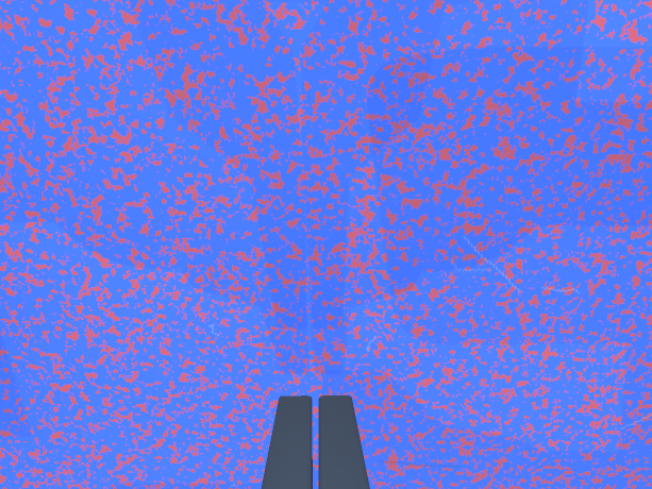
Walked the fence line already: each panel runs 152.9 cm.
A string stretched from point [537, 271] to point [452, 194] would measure 2 cm.
